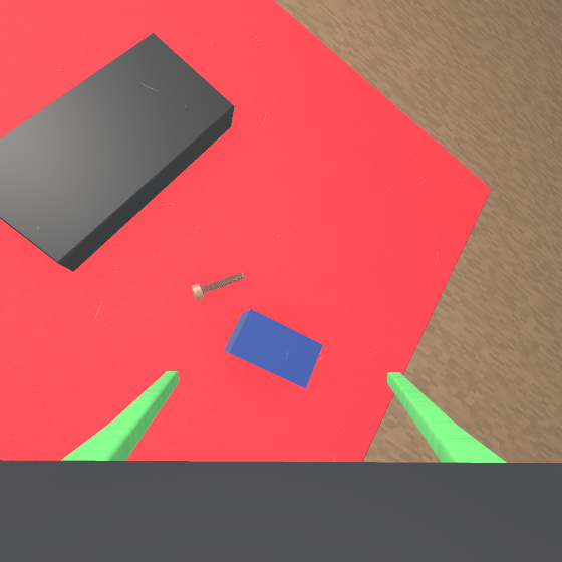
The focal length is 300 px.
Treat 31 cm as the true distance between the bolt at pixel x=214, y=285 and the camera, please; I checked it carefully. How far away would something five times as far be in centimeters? 155
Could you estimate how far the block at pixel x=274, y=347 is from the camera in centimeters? 27.1
